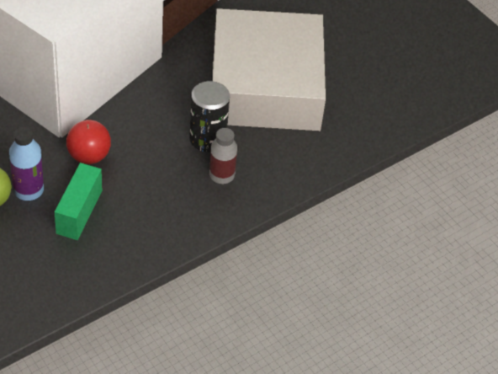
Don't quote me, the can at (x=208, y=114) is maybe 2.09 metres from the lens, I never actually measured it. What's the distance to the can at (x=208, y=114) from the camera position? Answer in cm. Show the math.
Real size ≈ 13.1 cm
Endpoints: (207, 152), (211, 81)
Size in the image = √((211 - 207)² + (152 - 81)²) = 71 px
Focal length ≈ 1220 px
Depth = focal length · real size / size in the image = 1220 · 13.1 / 71 = 225.1 cm
